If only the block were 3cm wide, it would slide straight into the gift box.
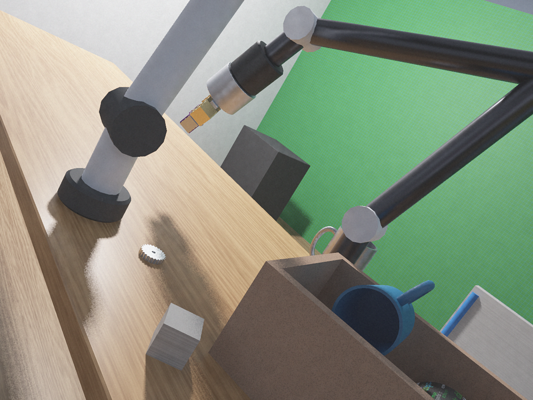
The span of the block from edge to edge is 4cm.
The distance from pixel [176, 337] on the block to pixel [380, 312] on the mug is 25cm.
